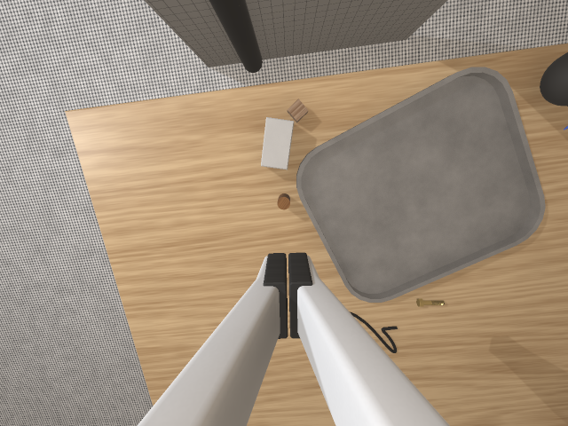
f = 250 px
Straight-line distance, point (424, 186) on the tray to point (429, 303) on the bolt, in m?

0.194 m.

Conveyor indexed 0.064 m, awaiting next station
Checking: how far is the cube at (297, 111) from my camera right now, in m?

0.345 m.

